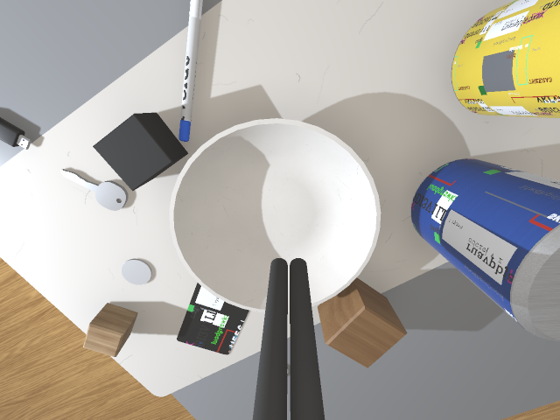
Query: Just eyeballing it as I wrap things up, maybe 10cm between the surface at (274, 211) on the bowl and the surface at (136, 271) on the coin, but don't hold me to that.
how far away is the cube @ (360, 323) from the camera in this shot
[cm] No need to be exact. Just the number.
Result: 21
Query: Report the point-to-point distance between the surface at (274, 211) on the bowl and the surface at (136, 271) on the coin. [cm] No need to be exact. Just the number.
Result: 13
